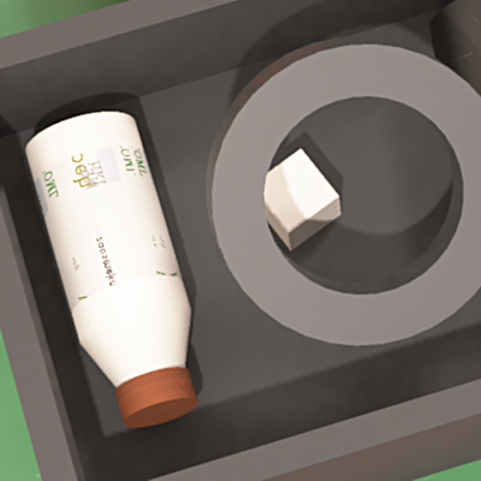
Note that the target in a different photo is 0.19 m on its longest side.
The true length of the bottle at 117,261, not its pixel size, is 0.13 m.
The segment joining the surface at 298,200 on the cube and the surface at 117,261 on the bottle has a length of 0.08 m.
